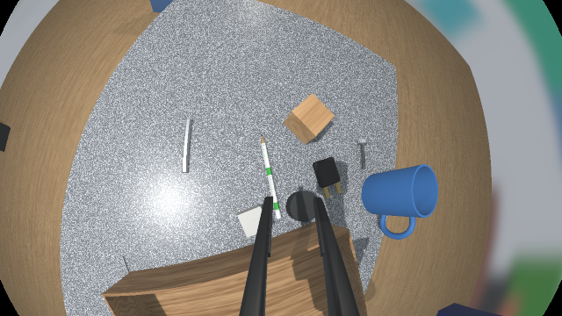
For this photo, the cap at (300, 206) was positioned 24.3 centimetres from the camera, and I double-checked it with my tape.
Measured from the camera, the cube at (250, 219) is 21.7 centimetres away.
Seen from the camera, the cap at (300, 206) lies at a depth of 24.3 centimetres.
